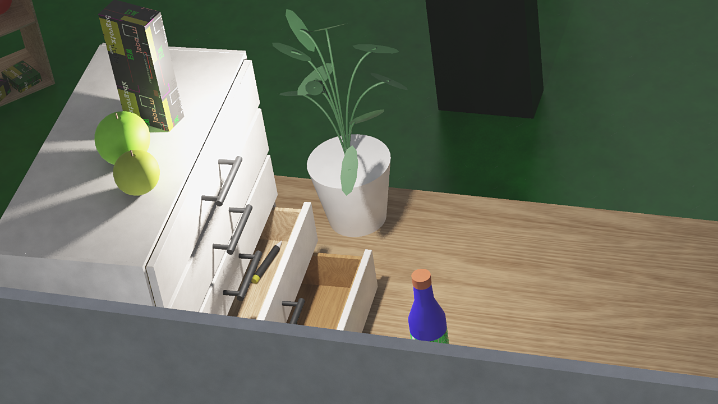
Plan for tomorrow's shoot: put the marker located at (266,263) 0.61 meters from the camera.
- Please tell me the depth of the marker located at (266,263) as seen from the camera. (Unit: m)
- Roughly 3.22 meters.
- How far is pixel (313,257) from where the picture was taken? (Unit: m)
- Around 3.28 meters.
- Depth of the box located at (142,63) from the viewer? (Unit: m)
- Close to 2.84 meters.
